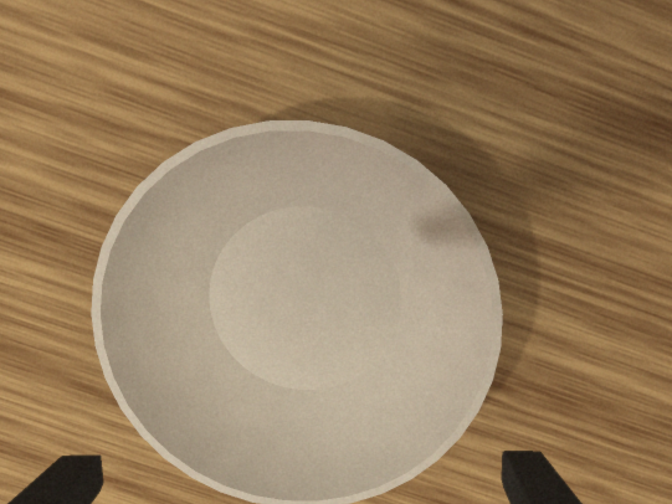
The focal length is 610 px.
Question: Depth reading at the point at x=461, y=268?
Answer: 20.3 cm

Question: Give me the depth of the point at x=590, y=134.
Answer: 21.4 cm

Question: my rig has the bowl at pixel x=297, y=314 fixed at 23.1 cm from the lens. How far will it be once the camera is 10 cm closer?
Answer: 13.1 cm

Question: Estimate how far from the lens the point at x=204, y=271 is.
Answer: 22.7 cm

